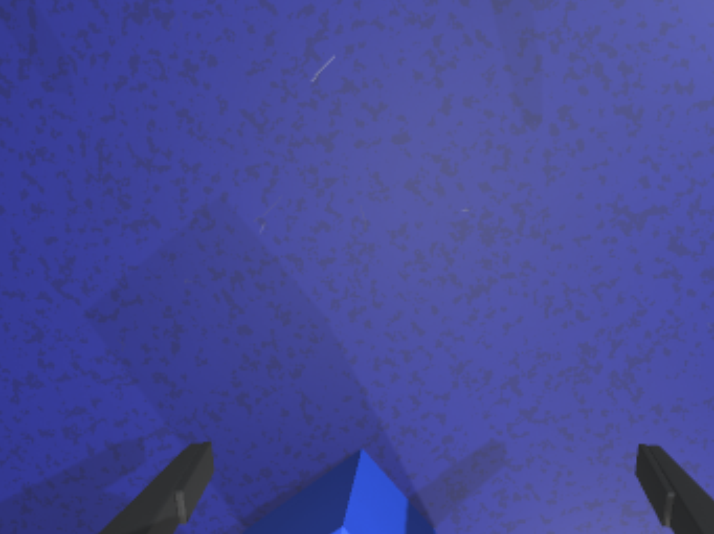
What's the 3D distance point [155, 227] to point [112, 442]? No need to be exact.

Straight line: 7 centimetres.

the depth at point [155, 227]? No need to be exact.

Roughly 20 centimetres from the viewpoint.

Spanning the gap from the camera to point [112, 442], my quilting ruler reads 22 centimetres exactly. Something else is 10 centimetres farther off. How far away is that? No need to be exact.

That would be 32 centimetres.

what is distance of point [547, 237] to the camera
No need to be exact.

That's 19 centimetres.

